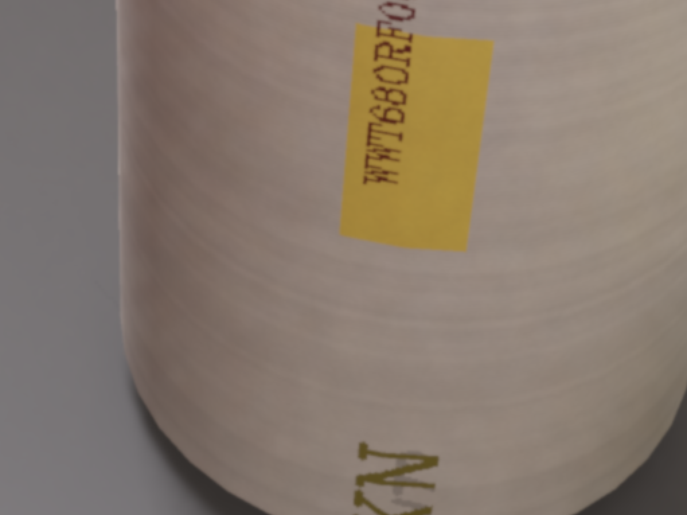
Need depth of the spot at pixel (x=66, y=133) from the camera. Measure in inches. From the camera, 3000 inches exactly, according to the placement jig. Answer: It looks closer to 15.1 inches, so I'd double-check that 3000 inches.
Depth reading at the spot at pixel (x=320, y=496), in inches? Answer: 12.8 inches, roughly.
